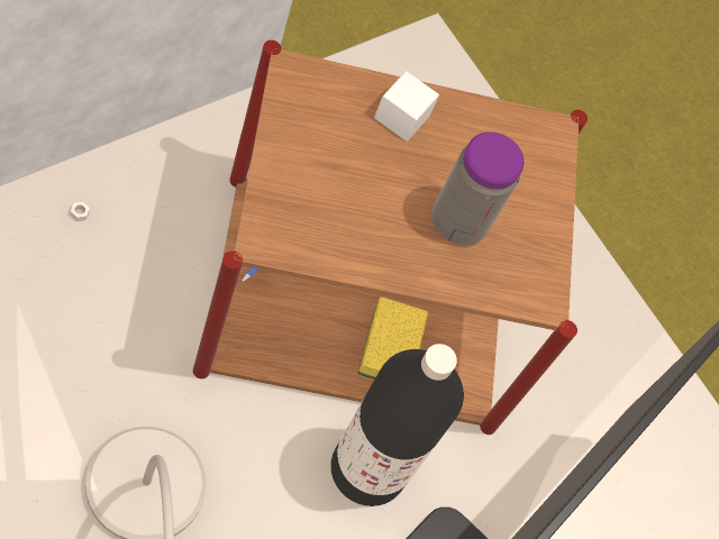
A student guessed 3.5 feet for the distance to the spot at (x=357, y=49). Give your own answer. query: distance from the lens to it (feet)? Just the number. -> 6
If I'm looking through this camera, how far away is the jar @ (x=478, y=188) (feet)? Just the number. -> 4.3
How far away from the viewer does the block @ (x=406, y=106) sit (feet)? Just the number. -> 4.6
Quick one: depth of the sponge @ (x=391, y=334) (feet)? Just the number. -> 5.3
